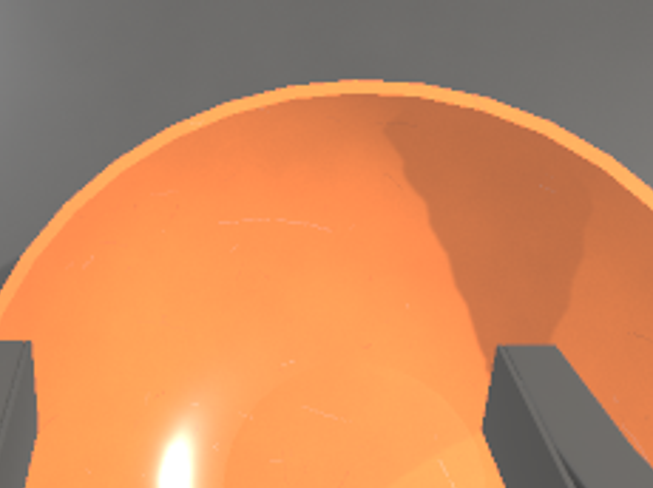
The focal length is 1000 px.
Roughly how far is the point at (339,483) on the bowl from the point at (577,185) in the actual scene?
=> About 8.7 centimeters, straight-line.
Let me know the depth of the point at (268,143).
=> 22.1 centimeters.
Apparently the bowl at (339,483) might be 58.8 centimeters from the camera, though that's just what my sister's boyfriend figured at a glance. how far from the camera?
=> It's roughly 23.4 centimeters from the lens.
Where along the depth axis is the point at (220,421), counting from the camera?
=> The depth is 24 centimeters.
